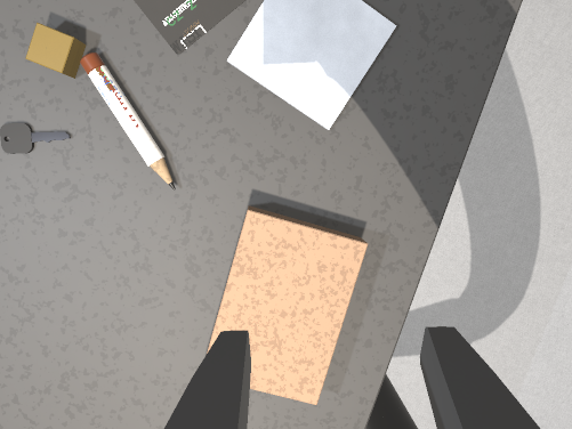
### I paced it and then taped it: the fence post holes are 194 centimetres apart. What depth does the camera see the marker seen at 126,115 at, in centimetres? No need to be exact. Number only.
37

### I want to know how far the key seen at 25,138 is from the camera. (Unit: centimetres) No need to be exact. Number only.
37

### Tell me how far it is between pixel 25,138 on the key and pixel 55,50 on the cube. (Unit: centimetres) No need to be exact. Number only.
7

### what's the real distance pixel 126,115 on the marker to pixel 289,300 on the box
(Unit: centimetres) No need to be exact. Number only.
18

